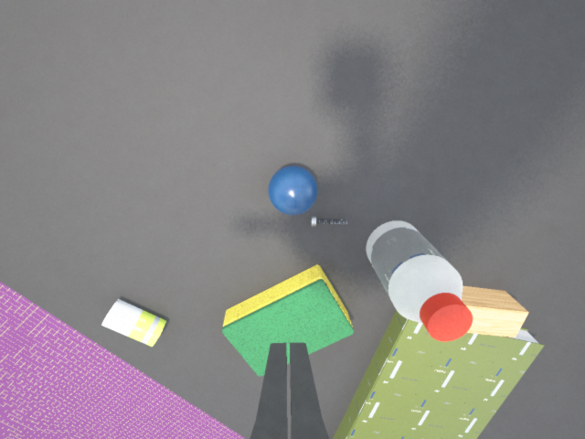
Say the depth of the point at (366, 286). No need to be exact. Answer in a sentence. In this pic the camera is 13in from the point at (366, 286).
It's 13in away.
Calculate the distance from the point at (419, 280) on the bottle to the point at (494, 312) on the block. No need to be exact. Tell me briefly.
5in
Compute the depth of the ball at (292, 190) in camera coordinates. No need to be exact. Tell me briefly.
Depth: 10in.
